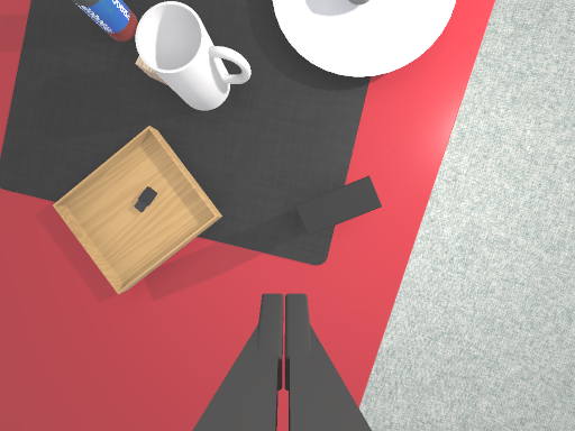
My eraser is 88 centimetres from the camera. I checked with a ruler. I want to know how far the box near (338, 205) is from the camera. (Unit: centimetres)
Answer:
19.7 centimetres
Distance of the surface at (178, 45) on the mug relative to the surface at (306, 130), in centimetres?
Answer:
17.8 centimetres
